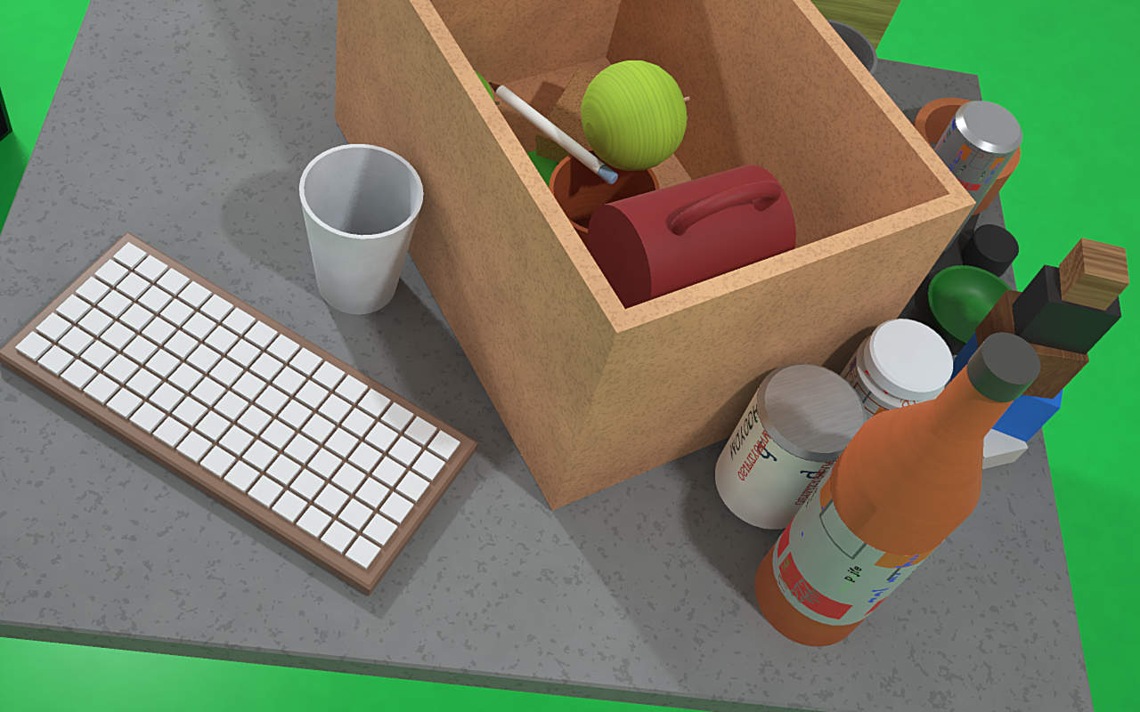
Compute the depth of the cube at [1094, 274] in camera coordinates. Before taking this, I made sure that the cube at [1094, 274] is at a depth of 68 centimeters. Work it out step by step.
Distance from the camera = 68.0 cm (from the question)
There's nothing to calculate: the depth is 68.0 cm.
